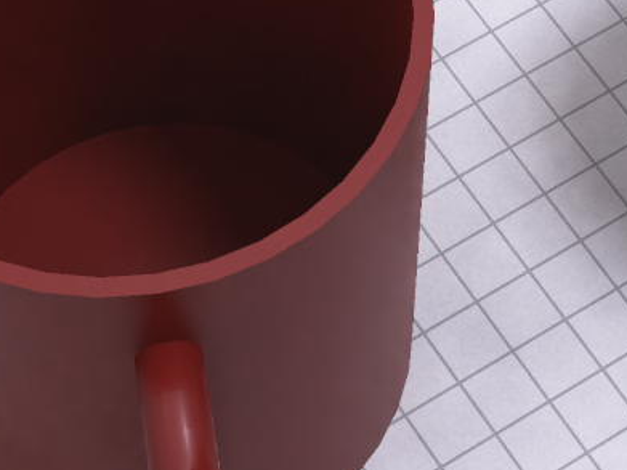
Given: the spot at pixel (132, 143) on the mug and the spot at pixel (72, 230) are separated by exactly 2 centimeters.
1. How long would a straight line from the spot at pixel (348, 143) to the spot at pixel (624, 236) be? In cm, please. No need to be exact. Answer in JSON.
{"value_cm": 5}
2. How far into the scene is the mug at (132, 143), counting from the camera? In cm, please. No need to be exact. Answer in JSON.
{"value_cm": 40}
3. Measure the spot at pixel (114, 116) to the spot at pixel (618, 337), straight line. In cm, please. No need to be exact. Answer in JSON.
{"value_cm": 10}
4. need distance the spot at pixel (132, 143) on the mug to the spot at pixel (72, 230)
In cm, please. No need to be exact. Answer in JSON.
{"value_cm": 2}
